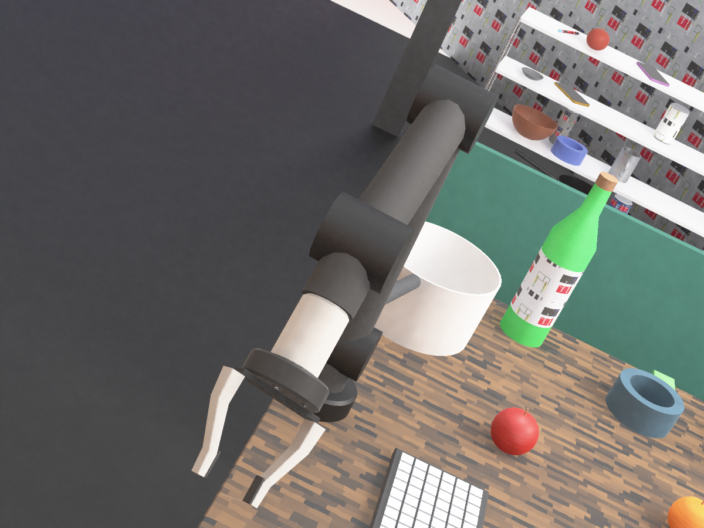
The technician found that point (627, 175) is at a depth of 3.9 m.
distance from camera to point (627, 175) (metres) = 3.9
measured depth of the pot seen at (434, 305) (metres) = 1.71
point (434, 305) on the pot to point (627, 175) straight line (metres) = 2.36
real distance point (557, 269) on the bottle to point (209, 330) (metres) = 1.58
